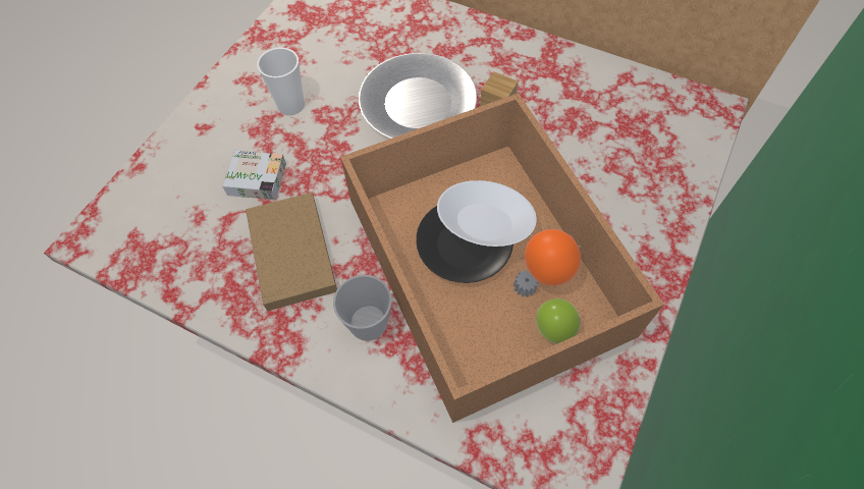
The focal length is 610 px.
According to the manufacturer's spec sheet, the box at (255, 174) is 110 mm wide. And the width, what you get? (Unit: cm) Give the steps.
Real span ~ 11.0 cm (from the question)
Answer: 11.0 cm
